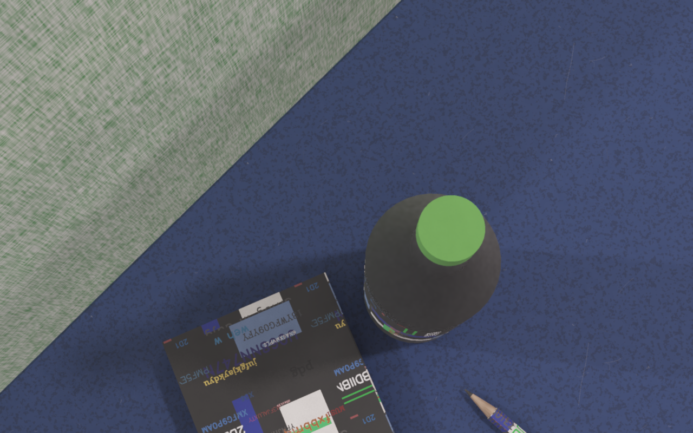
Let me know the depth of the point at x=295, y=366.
718 mm.

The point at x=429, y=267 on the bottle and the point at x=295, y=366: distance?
257 mm.

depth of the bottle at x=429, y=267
487 mm.

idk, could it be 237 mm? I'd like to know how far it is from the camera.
487 mm.

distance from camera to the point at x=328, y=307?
725 mm.

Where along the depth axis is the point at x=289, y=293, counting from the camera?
727 mm.

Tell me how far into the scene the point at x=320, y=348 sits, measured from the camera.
720 mm.

